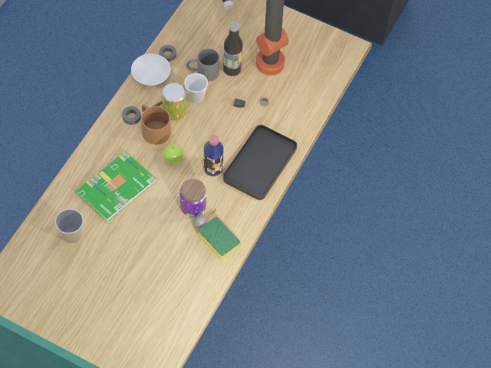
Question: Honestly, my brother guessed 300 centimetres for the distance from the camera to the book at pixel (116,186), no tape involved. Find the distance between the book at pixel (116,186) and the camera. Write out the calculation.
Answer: Real span ≈ 20.4 cm
Edges: (91, 206), (140, 165)
Span in pixels = √((140 − 91)² + (206 − 165)²) = 64 px
Focal length ≈ 1120 px
Depth = focal length × real span / span in pixels = 1120 × 20.4 / 64 = 357.0 cm
